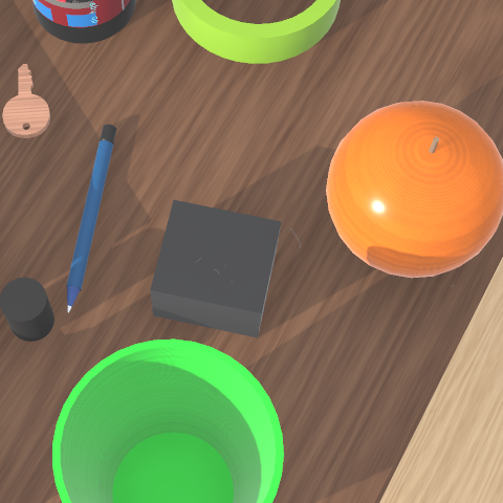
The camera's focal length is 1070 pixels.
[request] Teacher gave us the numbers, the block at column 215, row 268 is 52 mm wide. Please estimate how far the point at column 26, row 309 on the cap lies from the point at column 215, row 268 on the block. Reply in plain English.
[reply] Straight line: 88 mm.
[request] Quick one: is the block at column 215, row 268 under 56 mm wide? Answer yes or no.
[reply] Yes.
